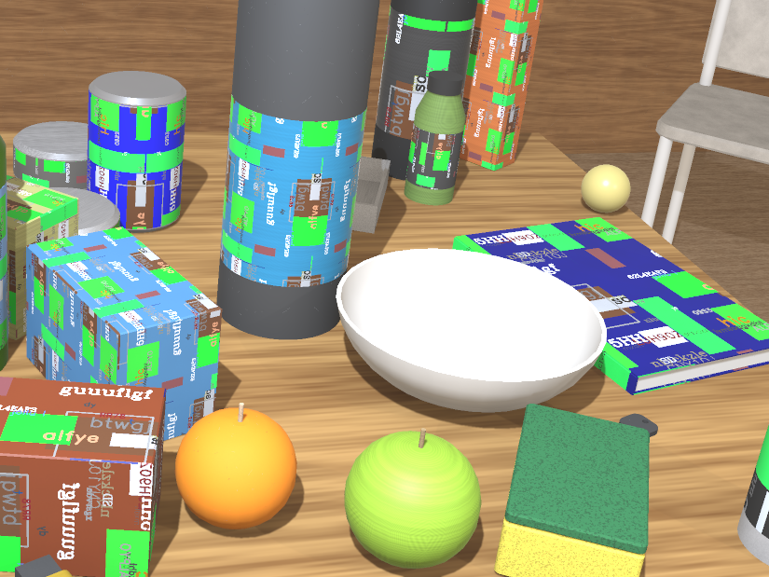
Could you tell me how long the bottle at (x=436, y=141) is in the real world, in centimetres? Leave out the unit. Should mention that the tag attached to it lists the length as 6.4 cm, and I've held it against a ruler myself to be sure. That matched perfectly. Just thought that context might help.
6.4

